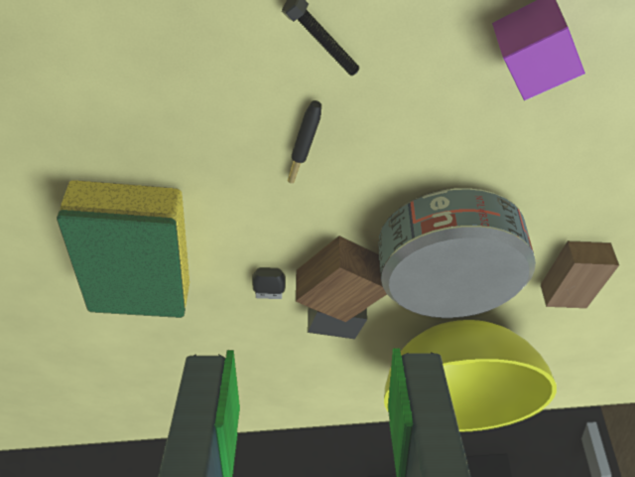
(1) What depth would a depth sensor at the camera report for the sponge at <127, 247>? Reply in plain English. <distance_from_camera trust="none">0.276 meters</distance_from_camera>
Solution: The depth is 0.332 meters.
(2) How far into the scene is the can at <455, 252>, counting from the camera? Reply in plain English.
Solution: 0.323 meters from the camera.
